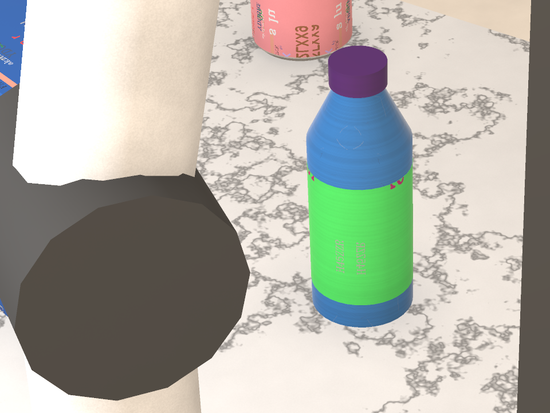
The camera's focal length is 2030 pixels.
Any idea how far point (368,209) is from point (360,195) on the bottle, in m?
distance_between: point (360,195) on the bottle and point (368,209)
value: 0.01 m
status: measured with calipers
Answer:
It's 0.01 m.
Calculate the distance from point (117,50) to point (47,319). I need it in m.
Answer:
I get 0.115 m.
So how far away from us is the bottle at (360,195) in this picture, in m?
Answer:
That's 1.063 m.
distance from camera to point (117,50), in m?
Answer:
It's 0.783 m away.
